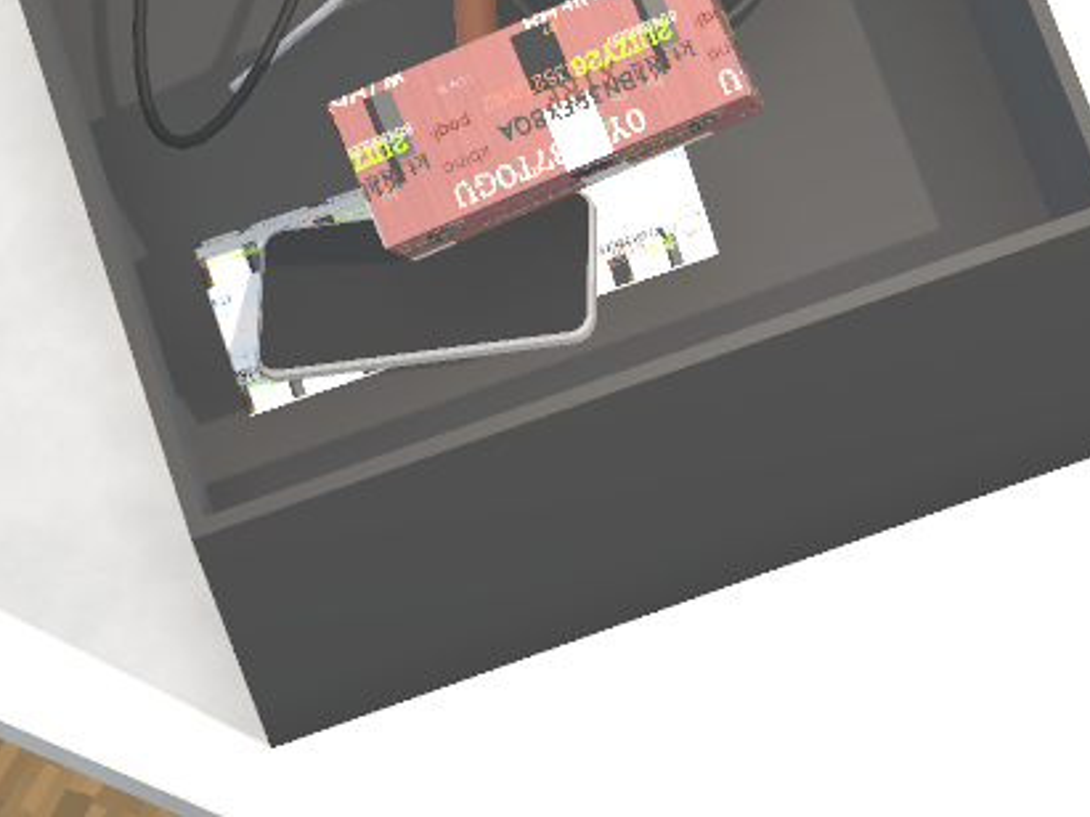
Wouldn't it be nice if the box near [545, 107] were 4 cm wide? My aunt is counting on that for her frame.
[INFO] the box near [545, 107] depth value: 293 cm
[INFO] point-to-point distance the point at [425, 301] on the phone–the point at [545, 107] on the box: 15 cm
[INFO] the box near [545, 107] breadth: 7 cm
